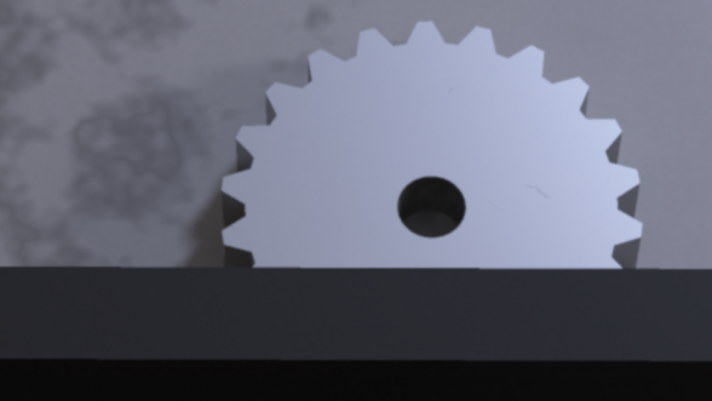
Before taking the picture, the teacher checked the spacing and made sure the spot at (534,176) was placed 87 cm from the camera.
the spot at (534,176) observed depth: 87 cm
